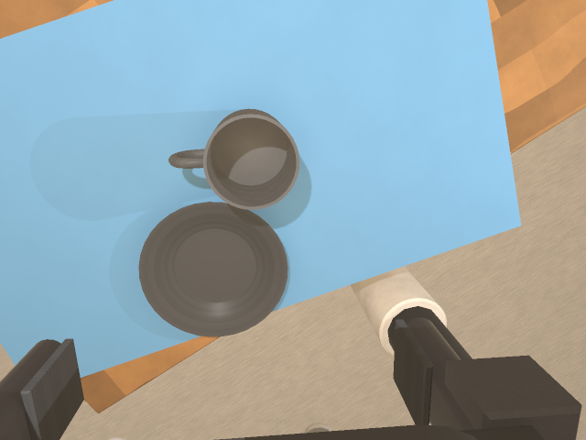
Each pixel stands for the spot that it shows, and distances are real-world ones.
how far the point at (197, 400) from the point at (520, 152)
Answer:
143 centimetres
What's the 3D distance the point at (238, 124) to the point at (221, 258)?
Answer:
16 centimetres
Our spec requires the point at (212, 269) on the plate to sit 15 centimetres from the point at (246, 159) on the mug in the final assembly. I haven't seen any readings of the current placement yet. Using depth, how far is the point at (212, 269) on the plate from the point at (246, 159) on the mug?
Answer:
14 centimetres
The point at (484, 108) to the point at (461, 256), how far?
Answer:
112 centimetres
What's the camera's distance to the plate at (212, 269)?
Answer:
50 centimetres
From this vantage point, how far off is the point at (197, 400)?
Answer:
157 centimetres
